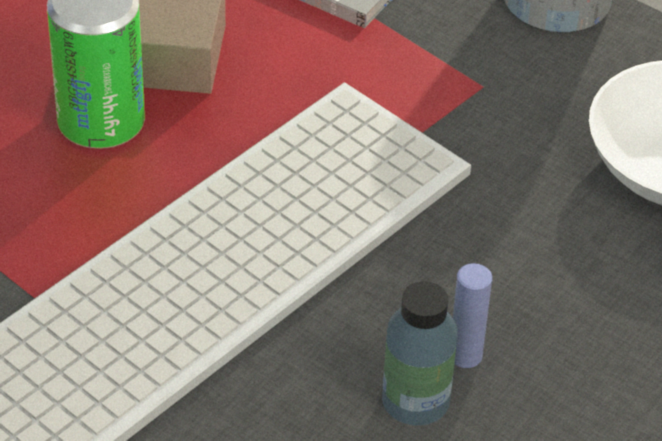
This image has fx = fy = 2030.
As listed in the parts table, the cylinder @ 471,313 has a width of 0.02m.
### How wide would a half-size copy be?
It works out to 0.01m.

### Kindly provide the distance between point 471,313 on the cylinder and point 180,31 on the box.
The distance from point 471,313 on the cylinder to point 180,31 on the box is 0.32m.

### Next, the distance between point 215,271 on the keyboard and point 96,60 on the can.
The vector from point 215,271 on the keyboard to point 96,60 on the can has a length of 0.16m.

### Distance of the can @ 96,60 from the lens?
The z-distance from the camera to the can @ 96,60 is 1.29m.

